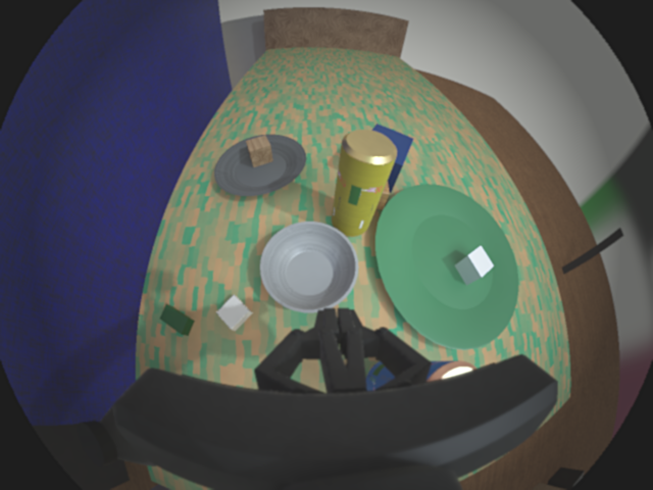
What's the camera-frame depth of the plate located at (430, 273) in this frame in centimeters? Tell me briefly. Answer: Somewhere near 26.4 cm.
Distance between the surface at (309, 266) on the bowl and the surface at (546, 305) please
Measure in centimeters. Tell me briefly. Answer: About 45.3 cm.
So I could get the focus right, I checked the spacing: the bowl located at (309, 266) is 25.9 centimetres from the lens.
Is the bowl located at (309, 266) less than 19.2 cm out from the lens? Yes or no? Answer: no
